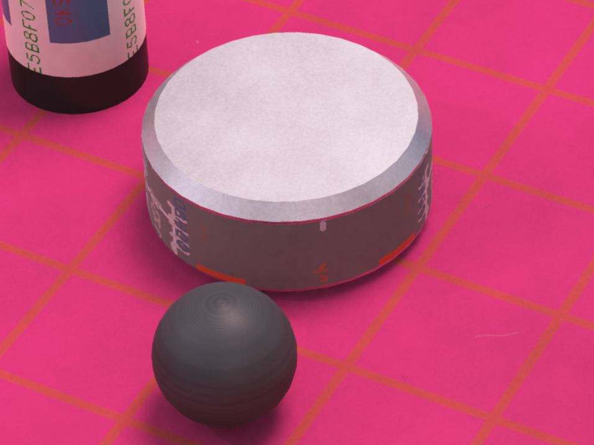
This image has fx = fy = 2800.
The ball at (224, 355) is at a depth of 74.4 cm.
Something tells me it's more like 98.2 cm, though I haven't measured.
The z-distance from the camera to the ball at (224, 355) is 74.4 cm.
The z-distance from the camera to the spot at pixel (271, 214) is 78.7 cm.
